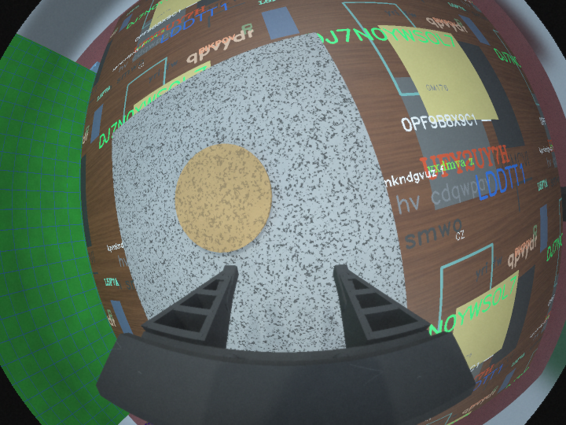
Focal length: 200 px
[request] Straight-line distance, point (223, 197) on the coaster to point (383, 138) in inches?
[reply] 5.4
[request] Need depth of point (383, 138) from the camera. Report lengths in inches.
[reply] 5.5
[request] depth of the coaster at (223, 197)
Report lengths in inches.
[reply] 6
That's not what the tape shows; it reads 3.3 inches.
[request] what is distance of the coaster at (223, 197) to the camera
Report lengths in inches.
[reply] 3.3
